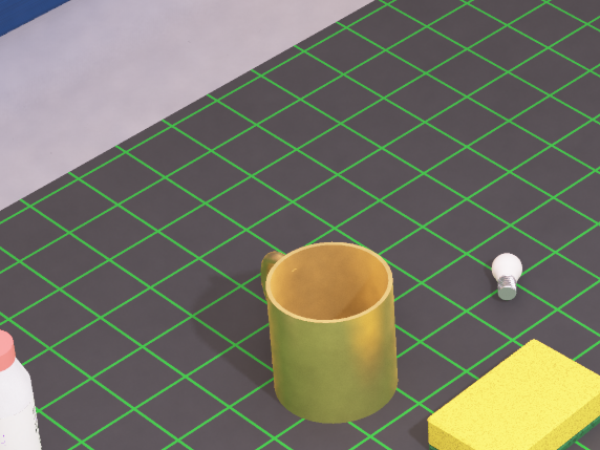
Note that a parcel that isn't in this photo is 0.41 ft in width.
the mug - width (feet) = 0.3
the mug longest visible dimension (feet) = 0.4
